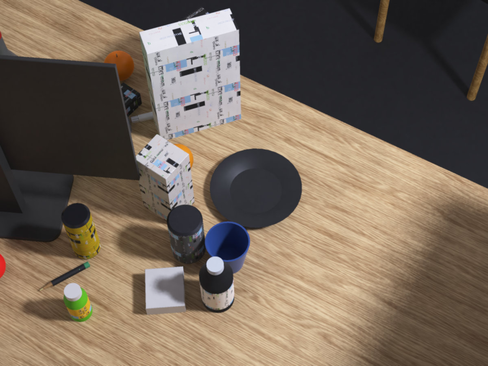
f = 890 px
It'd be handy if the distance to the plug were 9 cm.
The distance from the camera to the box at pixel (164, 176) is 161 cm.
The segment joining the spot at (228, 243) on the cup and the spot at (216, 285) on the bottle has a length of 16 cm.
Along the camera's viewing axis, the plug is 188 cm out.
